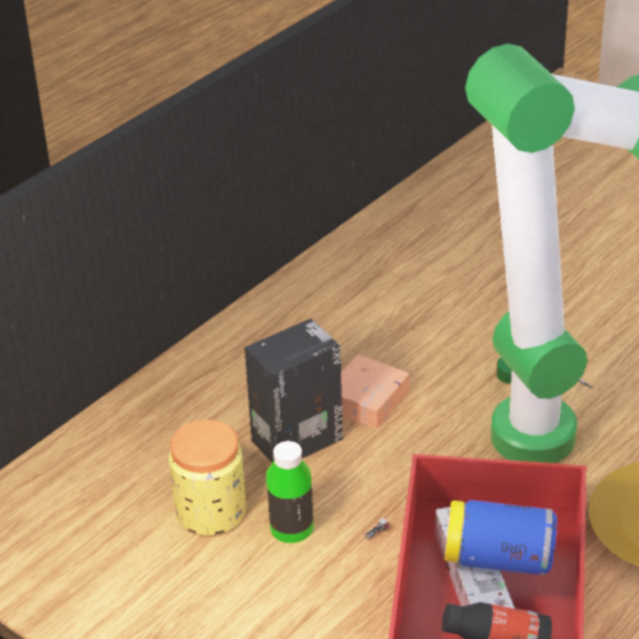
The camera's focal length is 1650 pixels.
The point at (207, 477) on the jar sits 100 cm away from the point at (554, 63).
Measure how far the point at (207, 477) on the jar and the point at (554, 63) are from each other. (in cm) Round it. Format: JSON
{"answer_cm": 100}
